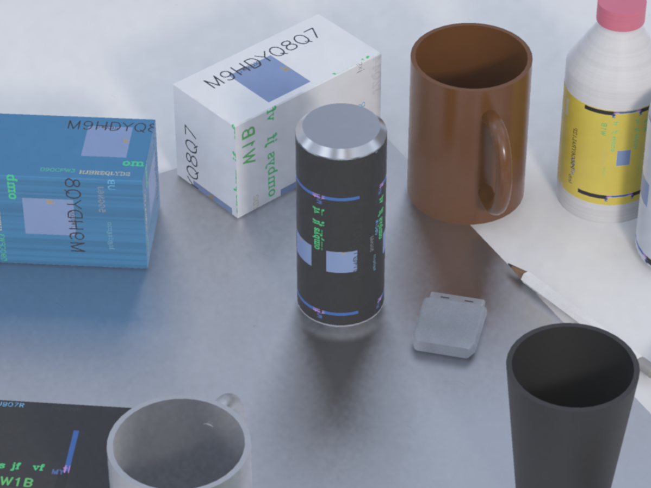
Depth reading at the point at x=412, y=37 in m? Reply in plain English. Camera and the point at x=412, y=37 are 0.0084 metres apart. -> I think there's been a mix-up: it looks like 1.69 metres, not 0.0084 metres.
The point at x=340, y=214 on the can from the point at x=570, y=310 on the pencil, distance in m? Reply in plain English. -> Around 0.16 metres.
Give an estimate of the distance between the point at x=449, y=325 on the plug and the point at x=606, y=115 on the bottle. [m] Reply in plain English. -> My estimate is 0.17 metres.
